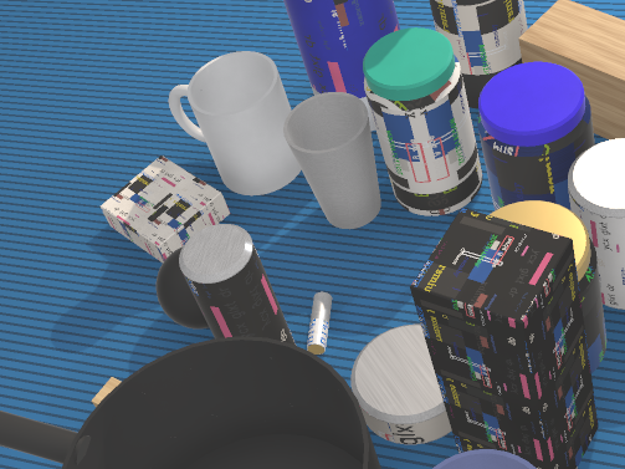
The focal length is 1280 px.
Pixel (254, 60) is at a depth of 108.4 centimeters.
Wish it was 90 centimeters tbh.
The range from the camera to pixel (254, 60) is 108.4 centimeters.
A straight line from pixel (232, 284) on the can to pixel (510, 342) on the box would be 22.8 centimeters long.
